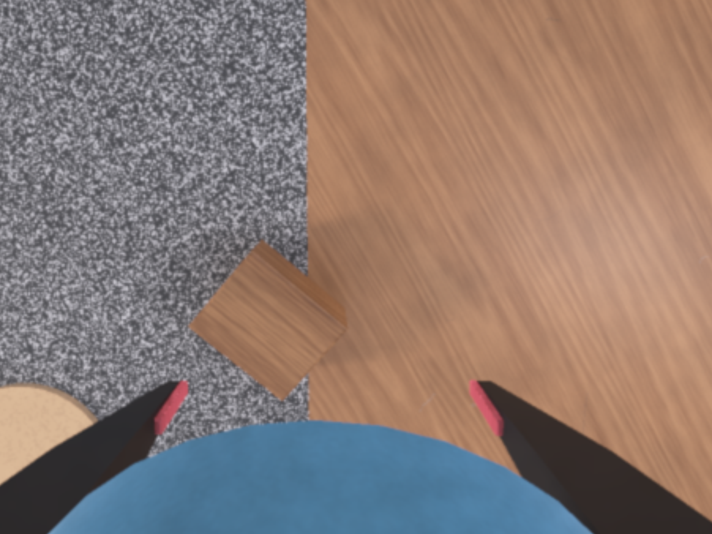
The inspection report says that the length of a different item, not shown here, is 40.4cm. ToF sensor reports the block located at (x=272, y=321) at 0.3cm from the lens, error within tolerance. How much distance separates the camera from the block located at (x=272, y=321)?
0.3cm can't be right. It looks like about 18.5cm.
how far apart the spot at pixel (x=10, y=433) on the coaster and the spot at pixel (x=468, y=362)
25.2cm
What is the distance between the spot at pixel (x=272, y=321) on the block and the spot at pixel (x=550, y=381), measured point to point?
15.4cm
